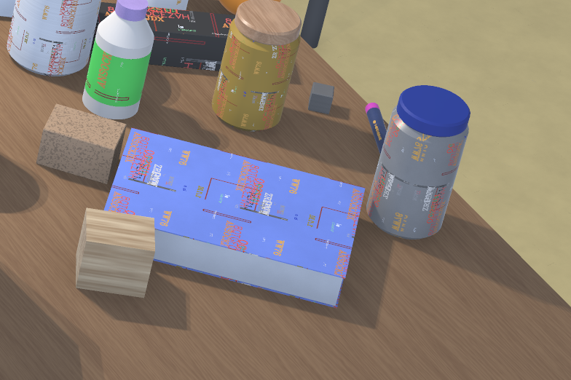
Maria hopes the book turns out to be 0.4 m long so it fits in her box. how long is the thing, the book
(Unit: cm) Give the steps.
Distance ≈ 324.2 cm
Opposite edges: (112, 186), (351, 248)
Size in pixels = √((351 − 112)² + (248 − 186)²) = 247 px
Focal length ≈ 3520 px
Real size = distance × size in pixels / focal length = 324.2 × 247 / 3520 = 22.7 cm
